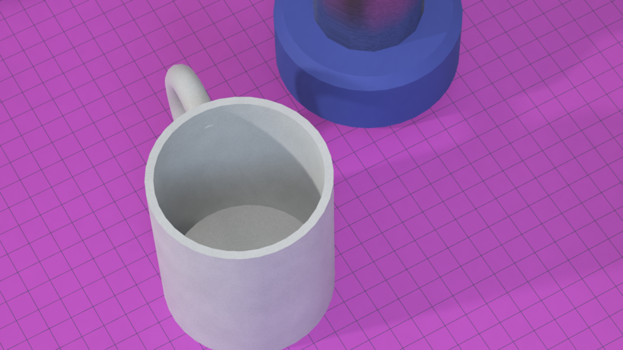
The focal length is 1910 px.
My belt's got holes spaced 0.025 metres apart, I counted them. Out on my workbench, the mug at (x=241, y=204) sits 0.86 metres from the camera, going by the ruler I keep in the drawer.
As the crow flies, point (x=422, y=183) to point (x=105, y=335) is 0.16 metres.
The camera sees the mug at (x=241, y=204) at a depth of 0.86 metres.
